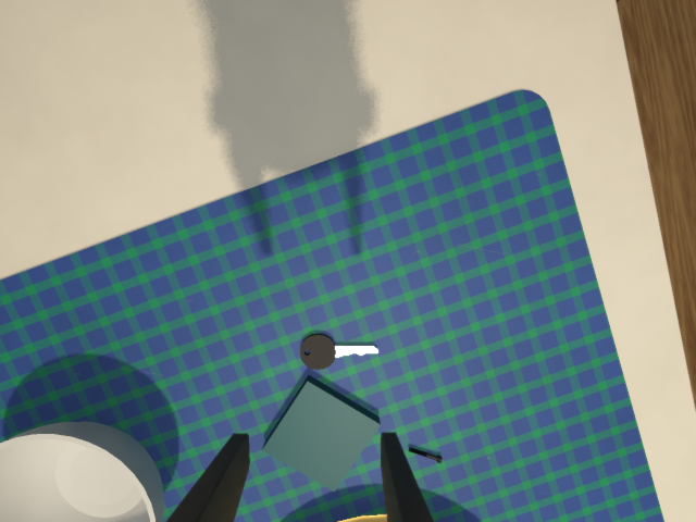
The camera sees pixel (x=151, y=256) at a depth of 235 mm.
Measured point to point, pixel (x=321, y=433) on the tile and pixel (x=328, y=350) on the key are 54 mm apart.
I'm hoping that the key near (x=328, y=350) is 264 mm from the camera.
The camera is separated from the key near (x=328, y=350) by 241 mm.
